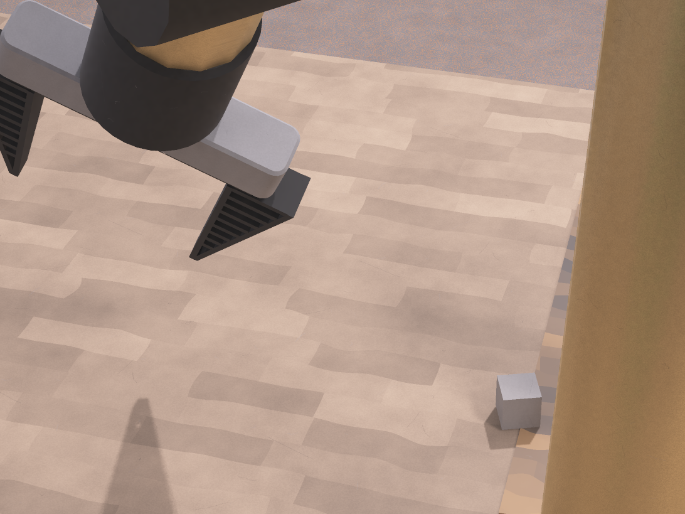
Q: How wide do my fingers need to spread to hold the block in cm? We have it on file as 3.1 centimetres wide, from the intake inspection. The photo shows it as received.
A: 3.1 centimetres
